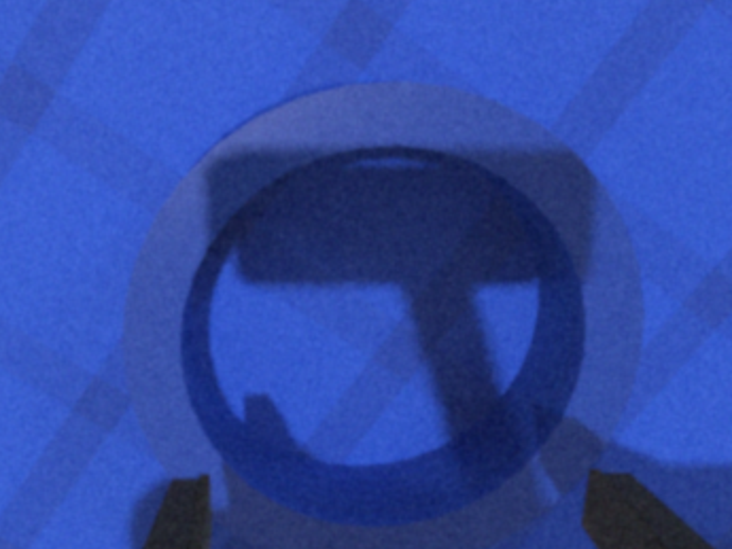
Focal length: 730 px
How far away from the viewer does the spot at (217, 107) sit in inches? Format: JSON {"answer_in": 5.7}
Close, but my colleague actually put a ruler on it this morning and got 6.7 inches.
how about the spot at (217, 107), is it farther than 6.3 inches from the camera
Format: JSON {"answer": true}
